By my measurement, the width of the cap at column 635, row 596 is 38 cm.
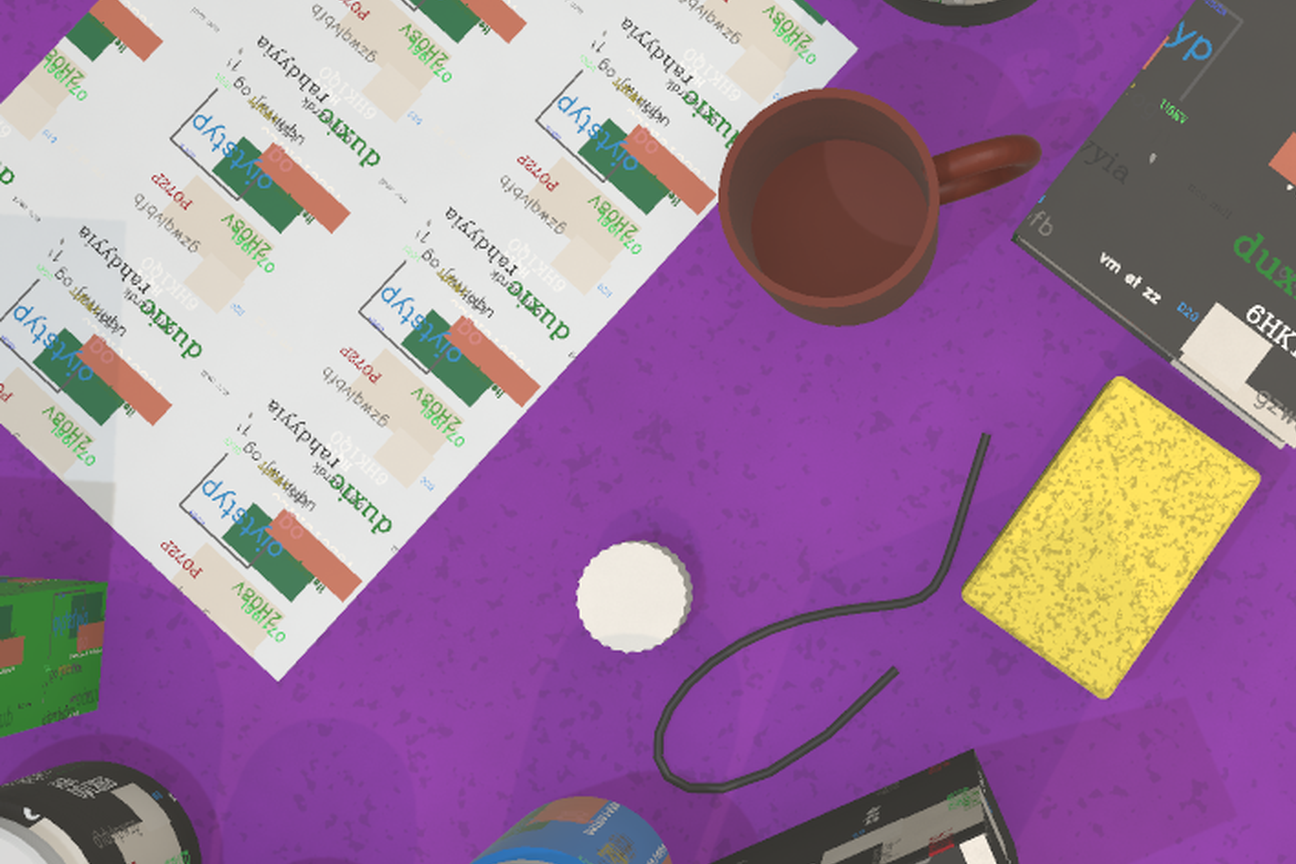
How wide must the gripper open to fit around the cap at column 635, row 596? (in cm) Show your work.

38 cm can't be right, so I'll go by the picture.
Distance ≈ 78.2 cm
Opposite edges: (578, 596), (691, 596)
Apparent span = 691 − 578 = 113 px
Focal length ≈ 2330 px
Real span = distance × apparent span ÷ focal length = 78.2 × 113 ÷ 2330 = 3.8 cm
